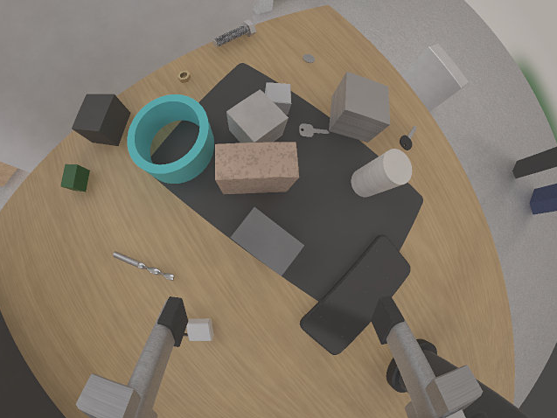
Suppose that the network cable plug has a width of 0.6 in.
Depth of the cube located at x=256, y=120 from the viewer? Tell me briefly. It's about 9.2 in away.
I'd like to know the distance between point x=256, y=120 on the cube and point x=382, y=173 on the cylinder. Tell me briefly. Around 5.5 in, point to point.
